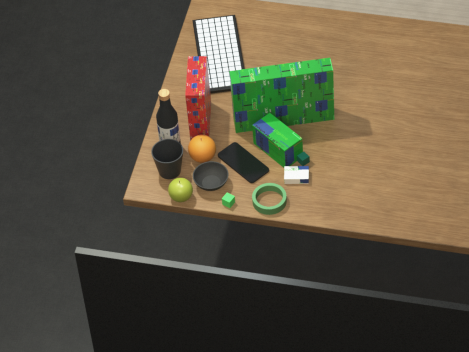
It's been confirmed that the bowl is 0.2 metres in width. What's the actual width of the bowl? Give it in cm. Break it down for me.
Real size: about 20.0 cm, as given
So the width is 20.0 cm.
